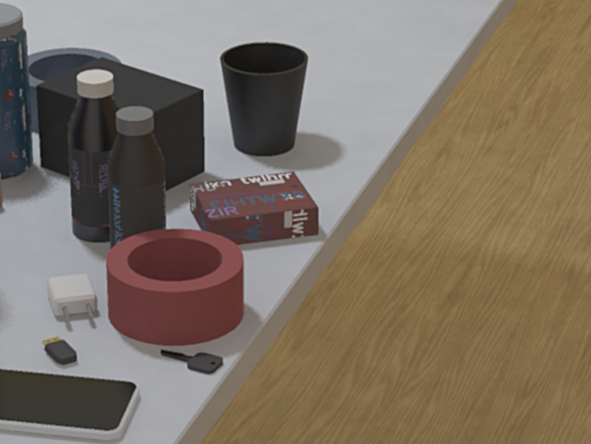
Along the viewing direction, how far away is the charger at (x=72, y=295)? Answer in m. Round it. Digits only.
1.7

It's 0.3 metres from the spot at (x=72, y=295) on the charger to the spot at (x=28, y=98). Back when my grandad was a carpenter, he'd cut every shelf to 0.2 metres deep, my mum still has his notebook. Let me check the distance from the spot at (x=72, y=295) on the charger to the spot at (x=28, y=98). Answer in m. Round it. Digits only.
0.3

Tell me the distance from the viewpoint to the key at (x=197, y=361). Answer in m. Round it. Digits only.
1.7

